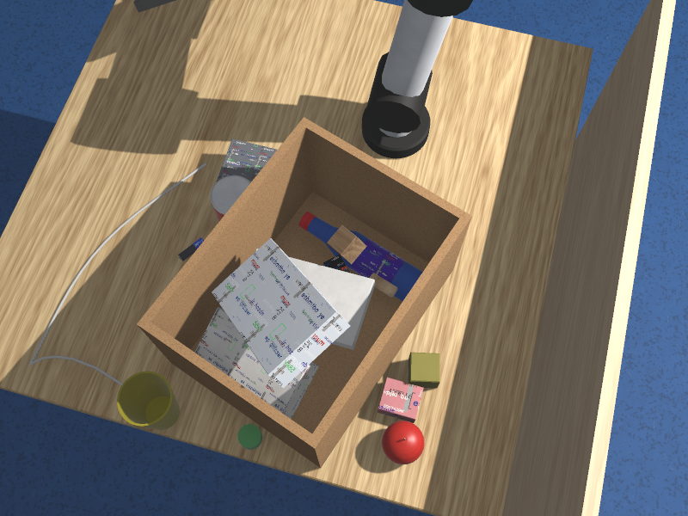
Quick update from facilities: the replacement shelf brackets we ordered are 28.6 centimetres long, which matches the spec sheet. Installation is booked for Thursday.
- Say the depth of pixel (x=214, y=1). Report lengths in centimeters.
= 153.2
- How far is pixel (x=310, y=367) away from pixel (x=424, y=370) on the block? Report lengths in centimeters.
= 19.4
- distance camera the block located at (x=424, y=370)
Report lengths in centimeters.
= 120.3
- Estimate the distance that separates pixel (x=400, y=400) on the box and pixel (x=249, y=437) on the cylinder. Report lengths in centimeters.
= 24.2
